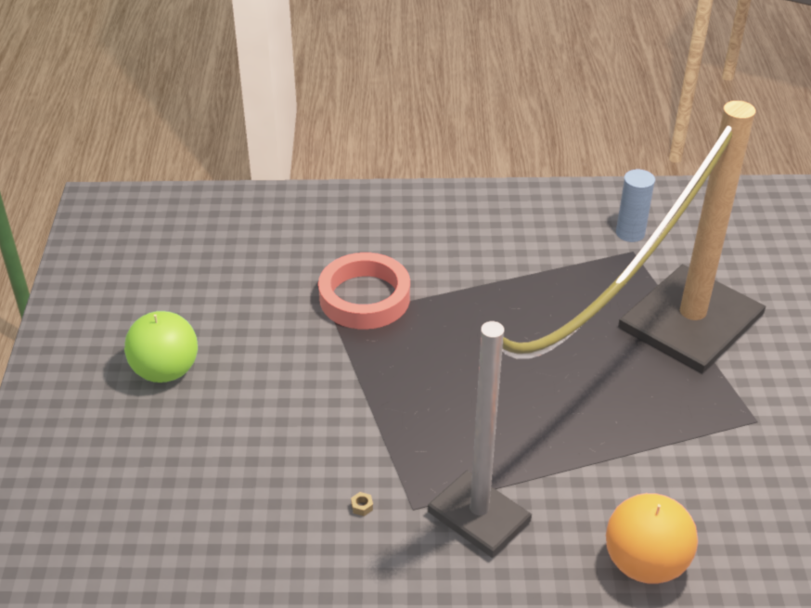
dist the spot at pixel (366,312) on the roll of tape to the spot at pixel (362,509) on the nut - 25.8 cm
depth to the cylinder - 138.2 cm
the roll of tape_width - 10 cm
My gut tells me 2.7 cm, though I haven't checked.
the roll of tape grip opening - 10 cm
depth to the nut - 113.3 cm
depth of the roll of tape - 130.8 cm
